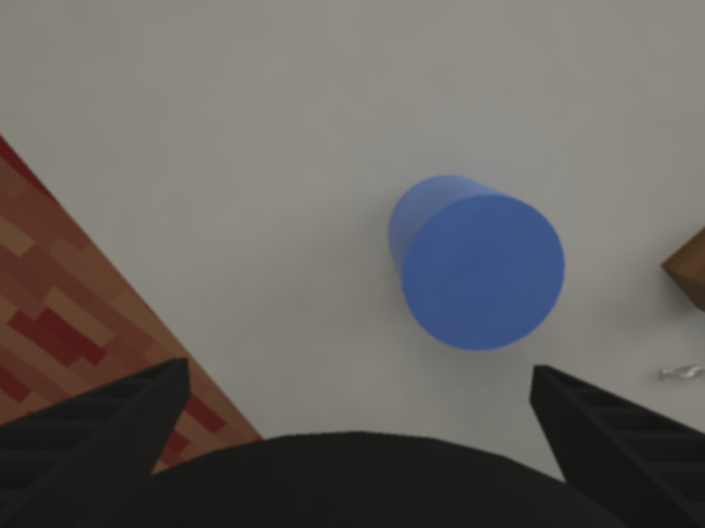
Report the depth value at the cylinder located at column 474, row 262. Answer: Approximately 14 centimetres.
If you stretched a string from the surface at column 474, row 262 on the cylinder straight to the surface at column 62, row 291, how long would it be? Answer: It's about 17 centimetres.
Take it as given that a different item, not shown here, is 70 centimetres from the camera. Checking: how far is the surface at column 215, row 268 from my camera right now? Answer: Roughly 21 centimetres from the viewpoint.
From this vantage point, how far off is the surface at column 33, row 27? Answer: 18 centimetres, roughly.
